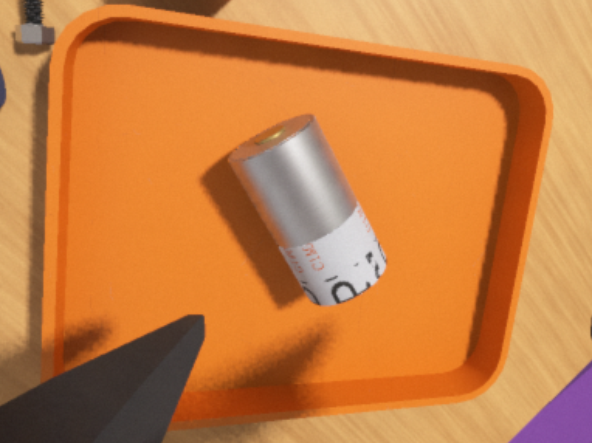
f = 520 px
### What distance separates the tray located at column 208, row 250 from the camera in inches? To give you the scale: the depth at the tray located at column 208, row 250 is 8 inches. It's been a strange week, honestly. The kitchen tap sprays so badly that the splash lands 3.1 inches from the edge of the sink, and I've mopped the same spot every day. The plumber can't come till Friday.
That's 8 inches.

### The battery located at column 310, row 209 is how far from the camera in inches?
6.8 inches.

